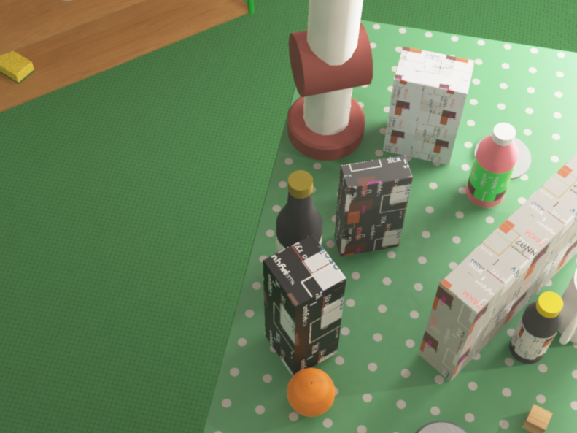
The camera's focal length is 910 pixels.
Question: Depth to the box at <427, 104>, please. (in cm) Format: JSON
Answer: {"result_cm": 129.4}

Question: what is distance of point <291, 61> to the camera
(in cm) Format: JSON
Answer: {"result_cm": 131.7}

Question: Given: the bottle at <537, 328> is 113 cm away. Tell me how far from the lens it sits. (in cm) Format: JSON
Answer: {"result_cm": 113}

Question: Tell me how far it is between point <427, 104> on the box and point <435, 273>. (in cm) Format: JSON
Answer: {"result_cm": 23.9}

